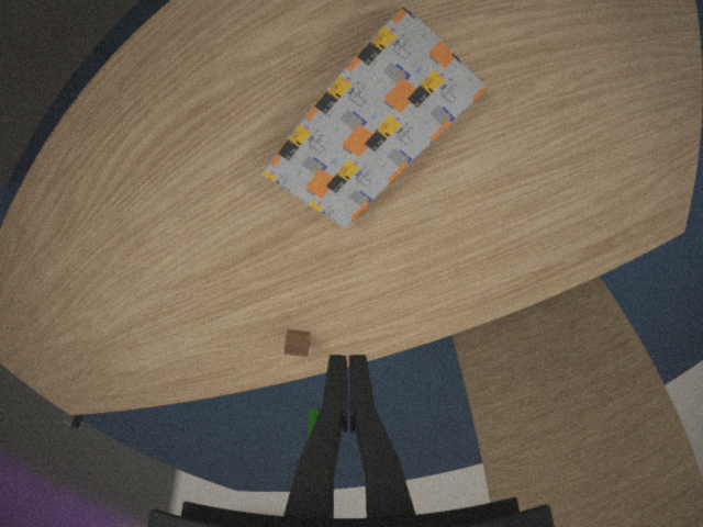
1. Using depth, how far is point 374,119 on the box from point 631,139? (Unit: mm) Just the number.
319
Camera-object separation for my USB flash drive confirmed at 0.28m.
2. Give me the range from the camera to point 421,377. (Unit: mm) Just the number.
1780
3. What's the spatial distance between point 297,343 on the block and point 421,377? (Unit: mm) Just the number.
1512
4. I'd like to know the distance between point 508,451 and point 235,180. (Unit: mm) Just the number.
1187
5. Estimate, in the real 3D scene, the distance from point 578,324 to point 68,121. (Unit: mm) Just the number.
1588
